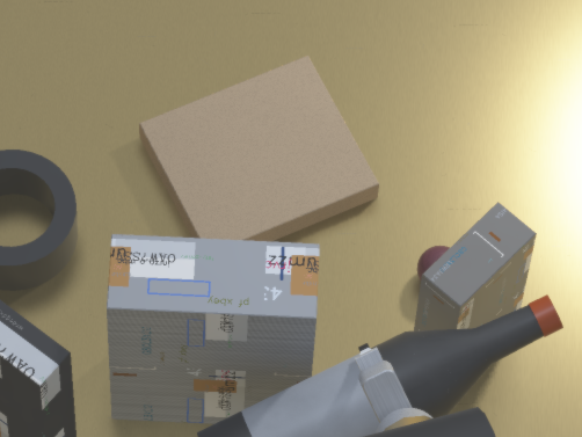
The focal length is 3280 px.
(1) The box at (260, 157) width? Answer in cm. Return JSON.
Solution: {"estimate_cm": 17}
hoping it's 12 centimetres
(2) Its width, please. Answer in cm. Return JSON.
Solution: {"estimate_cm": 17}
